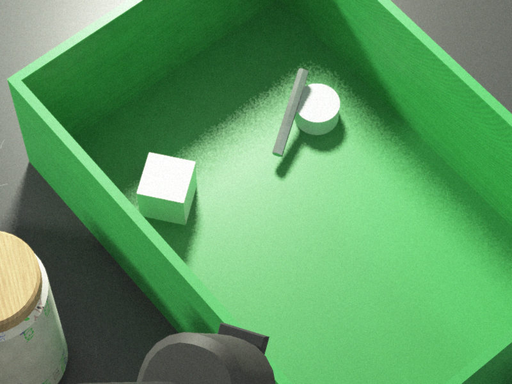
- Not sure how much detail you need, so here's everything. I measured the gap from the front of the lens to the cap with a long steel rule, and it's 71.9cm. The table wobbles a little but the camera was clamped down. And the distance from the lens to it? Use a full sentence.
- The camera depth at the cap is 71.9cm.
